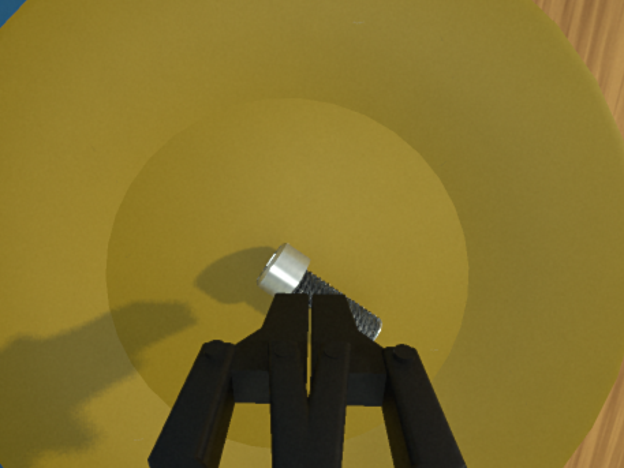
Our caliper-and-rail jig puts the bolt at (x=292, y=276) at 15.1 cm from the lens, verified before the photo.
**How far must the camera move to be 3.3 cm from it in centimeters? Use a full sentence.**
That comes to 11.8 cm.

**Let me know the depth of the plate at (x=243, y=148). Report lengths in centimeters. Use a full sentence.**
The range from the camera to the plate at (x=243, y=148) is 16.6 cm.

